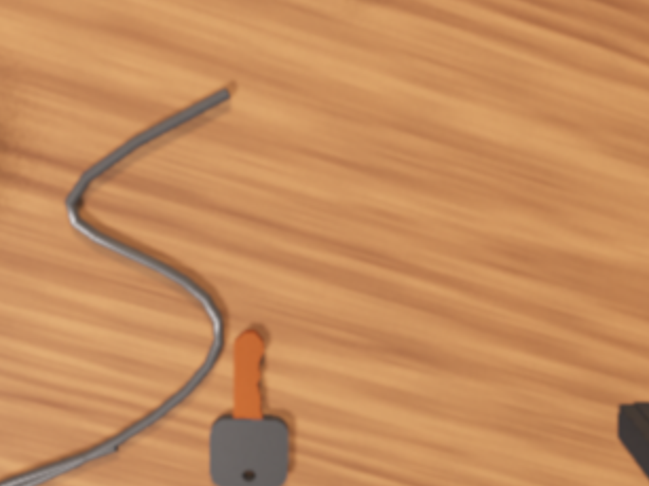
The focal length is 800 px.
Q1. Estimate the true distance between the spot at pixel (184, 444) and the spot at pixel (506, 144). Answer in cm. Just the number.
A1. 12.7

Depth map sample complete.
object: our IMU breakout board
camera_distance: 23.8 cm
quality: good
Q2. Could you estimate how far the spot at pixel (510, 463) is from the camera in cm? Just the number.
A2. 24.1

